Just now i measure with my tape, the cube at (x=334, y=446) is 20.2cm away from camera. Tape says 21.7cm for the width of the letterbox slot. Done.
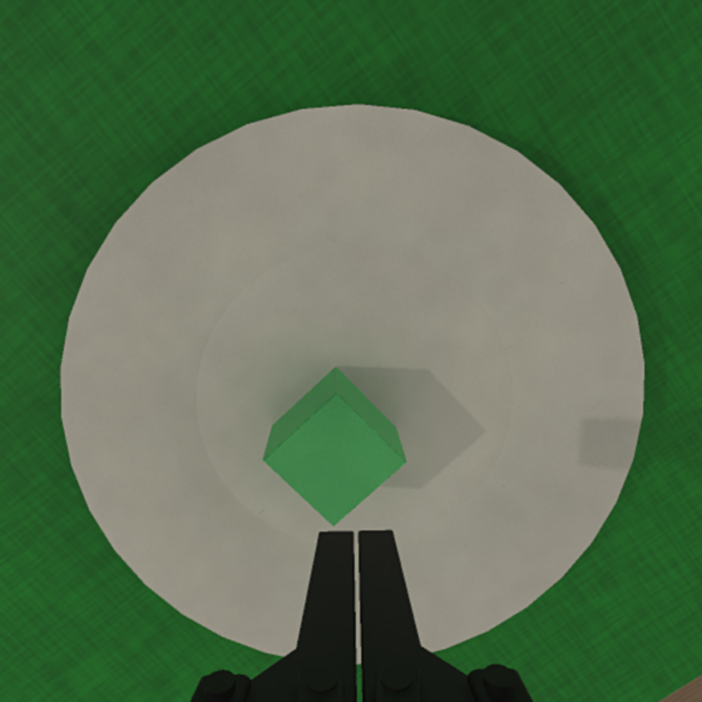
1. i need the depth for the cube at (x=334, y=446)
20.2cm
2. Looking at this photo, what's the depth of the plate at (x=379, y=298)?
~22.7cm
